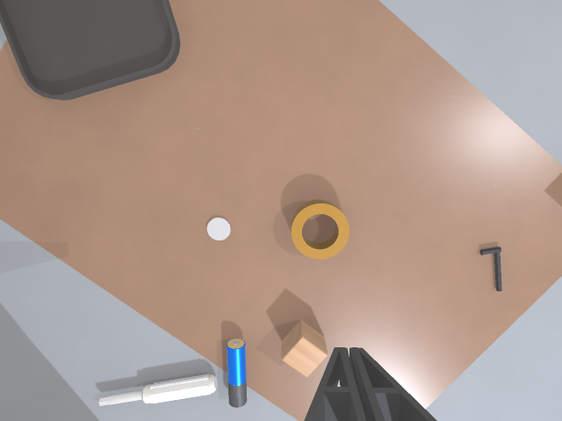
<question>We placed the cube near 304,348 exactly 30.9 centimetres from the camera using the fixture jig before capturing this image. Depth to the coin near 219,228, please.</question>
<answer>Roughly 31.6 centimetres</answer>
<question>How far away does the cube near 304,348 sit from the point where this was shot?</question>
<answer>30.9 centimetres</answer>
